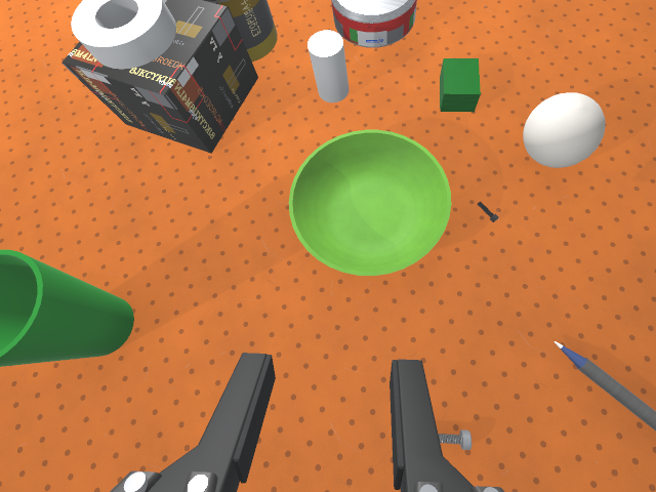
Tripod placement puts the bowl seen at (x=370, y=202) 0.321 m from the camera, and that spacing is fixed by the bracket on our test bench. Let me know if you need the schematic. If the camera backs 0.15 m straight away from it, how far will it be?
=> 0.471 m
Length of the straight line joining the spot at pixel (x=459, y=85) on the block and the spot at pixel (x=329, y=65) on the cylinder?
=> 0.127 m
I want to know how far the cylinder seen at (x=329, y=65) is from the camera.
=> 0.326 m
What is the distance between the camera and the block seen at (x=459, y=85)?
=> 0.326 m
